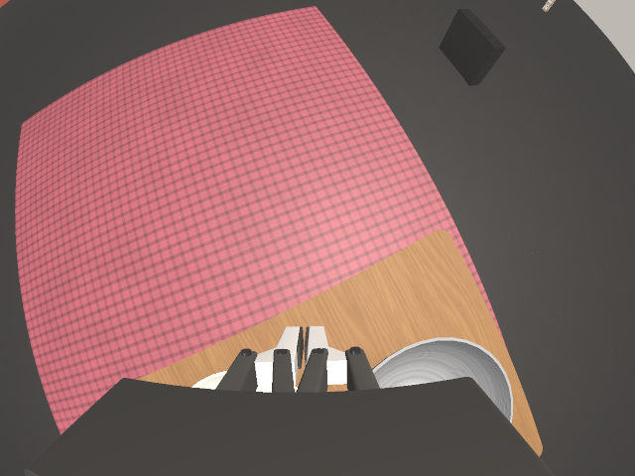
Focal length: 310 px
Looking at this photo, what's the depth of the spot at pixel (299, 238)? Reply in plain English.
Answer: 356 millimetres from the camera.
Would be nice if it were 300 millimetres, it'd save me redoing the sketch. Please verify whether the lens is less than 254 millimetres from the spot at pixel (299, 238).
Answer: No.
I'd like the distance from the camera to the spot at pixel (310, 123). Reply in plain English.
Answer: Looks like 397 millimetres.
